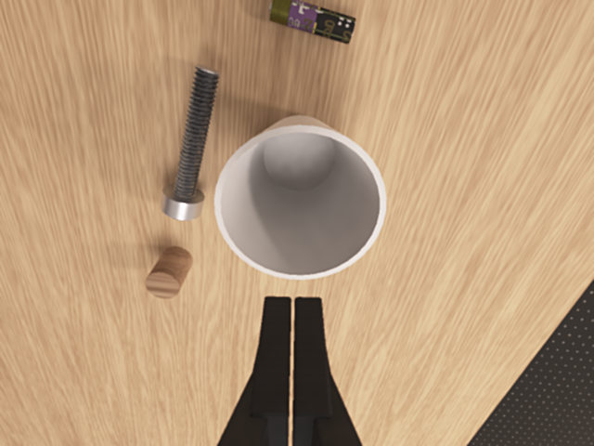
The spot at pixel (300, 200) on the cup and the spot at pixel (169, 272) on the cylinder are 11.8 centimeters apart.
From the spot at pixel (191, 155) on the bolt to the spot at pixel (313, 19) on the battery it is 11.4 centimeters.
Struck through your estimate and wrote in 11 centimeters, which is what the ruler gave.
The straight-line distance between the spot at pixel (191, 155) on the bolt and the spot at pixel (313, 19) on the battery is 11 centimeters.
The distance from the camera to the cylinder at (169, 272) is 23.9 centimeters.
